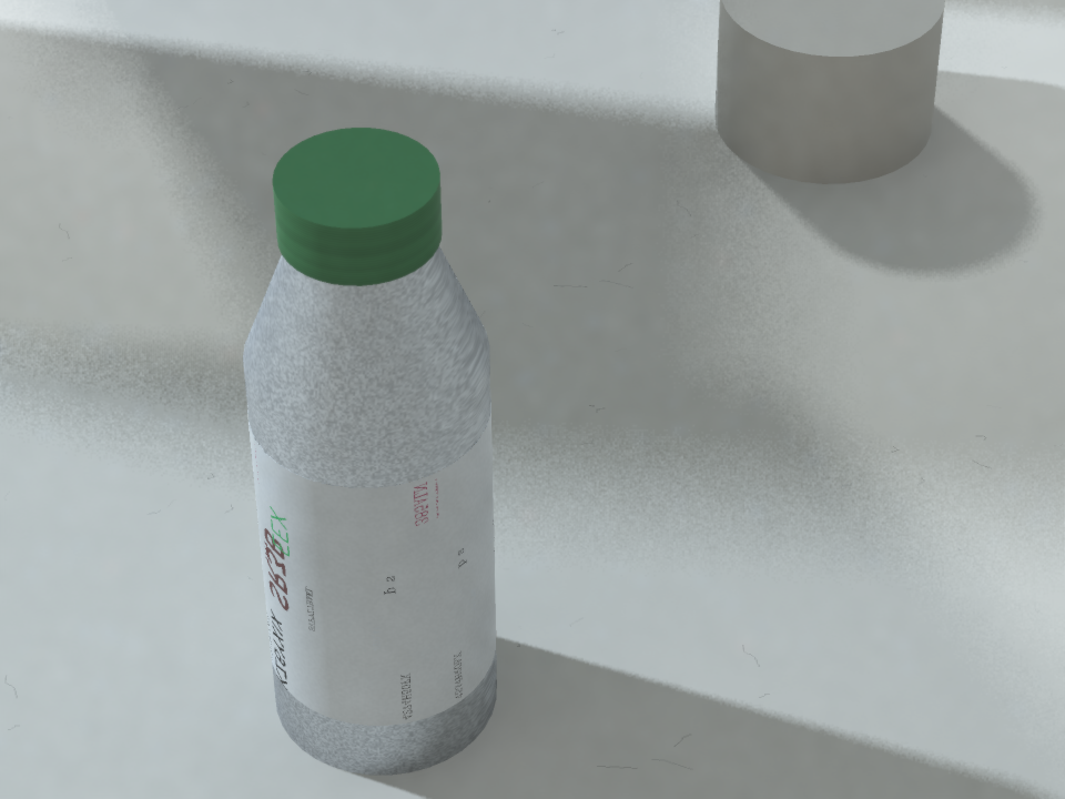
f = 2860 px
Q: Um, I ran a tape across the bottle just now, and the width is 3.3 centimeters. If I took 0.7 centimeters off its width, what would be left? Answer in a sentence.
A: Going by the figure you gave, it's 2.6 centimeters.
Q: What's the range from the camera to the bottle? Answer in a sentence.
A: The depth is 38.2 centimeters.
